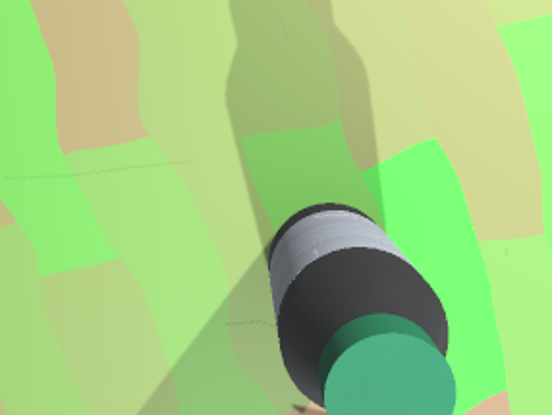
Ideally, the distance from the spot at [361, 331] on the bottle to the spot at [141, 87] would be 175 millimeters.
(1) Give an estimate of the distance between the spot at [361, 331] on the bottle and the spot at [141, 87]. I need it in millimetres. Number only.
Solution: 137
